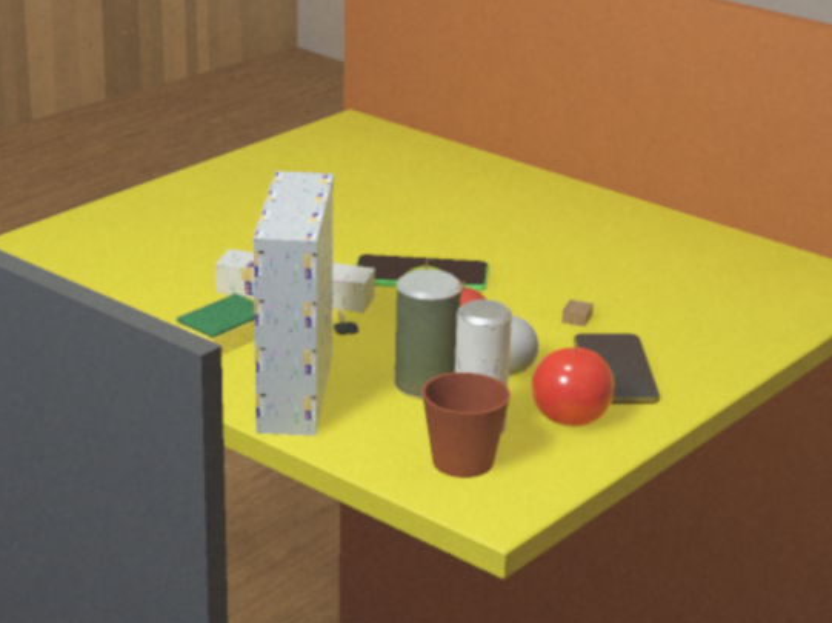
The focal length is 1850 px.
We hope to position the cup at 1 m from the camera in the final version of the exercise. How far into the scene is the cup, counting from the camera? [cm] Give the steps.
True size ≈ 7.2 cm
Endpoints: (426, 425), (502, 425)
Size in pixels = 502 − 426 = 76 px
Distance = focal length × true size / size in pixels = 1850 × 7.2 / 76 = 175.3 cm
